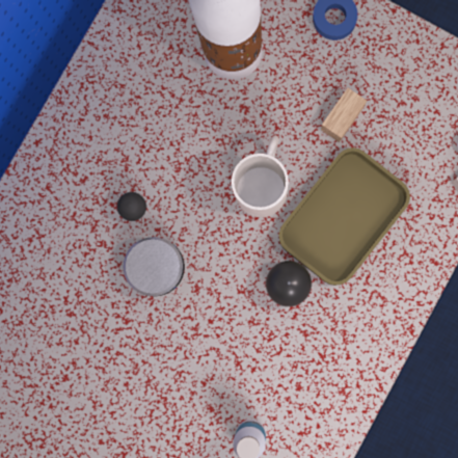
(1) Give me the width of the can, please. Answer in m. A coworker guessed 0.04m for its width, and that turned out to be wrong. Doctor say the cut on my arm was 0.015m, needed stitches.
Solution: 0.086 m
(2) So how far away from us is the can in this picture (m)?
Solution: 1.113 m
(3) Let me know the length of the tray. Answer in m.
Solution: 0.184 m
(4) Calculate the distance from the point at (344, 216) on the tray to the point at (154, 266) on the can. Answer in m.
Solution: 0.287 m
